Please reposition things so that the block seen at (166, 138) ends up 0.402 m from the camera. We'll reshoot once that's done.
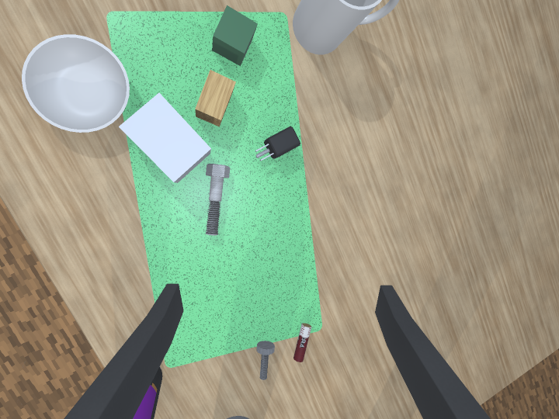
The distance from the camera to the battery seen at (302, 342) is 0.424 m.
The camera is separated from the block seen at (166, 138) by 0.327 m.
